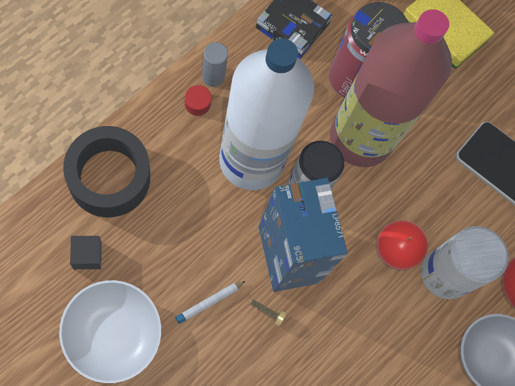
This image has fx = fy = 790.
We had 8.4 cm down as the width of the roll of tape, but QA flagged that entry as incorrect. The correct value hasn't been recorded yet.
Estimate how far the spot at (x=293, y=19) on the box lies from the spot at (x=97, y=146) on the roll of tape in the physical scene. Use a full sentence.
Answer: The spot at (x=97, y=146) on the roll of tape and the spot at (x=293, y=19) on the box are 32.6 cm apart.
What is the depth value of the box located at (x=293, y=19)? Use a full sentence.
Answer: The box located at (x=293, y=19) has a depth from the camera of 110.2 cm.
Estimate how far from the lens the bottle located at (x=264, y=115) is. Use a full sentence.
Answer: The depth at the bottle located at (x=264, y=115) is 82.6 cm.
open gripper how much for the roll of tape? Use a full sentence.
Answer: Measured across, the roll of tape comes to 10.9 cm.
